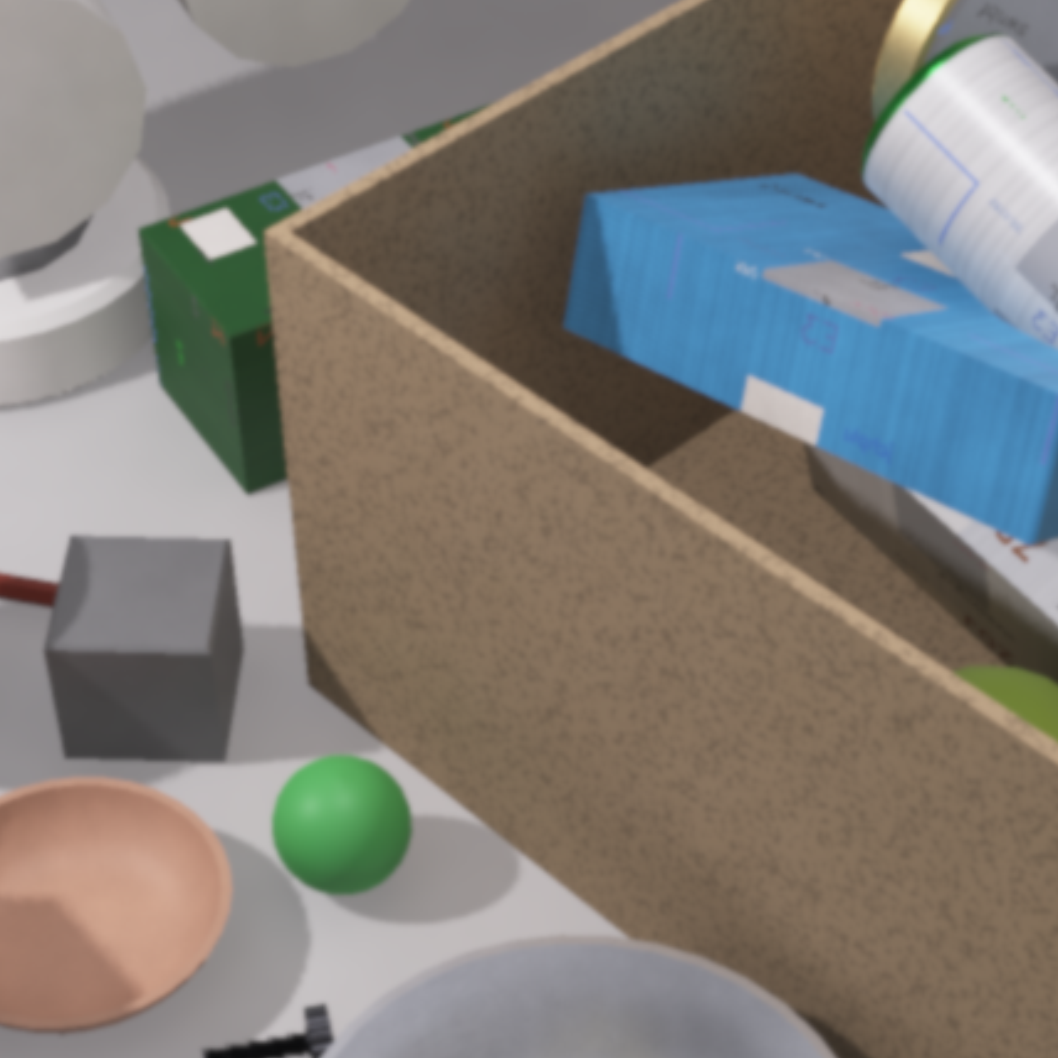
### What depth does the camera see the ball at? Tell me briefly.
76.1 cm or so.

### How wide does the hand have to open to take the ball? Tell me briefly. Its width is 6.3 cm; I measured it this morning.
6.3 cm

